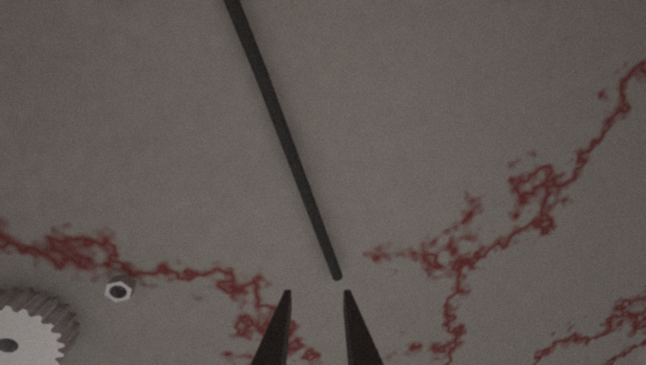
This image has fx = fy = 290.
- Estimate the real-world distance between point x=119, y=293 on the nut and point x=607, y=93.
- 314 mm
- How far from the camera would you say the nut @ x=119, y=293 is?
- 171 mm
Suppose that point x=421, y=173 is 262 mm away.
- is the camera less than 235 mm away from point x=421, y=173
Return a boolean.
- false
